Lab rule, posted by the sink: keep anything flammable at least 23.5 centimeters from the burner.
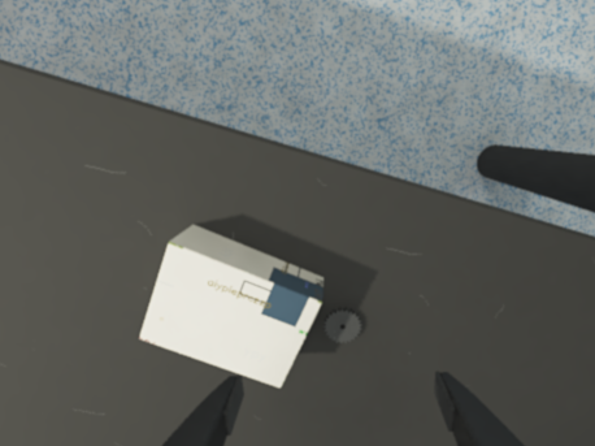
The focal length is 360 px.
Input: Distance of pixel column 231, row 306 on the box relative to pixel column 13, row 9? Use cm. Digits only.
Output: 104.1
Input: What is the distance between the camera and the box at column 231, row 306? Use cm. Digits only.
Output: 33.3
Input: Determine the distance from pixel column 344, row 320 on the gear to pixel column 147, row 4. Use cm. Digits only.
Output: 91.6
